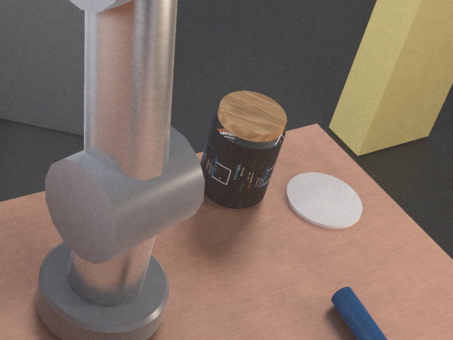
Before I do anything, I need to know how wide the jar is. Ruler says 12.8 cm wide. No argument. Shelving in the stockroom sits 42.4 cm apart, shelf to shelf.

12.8 cm.

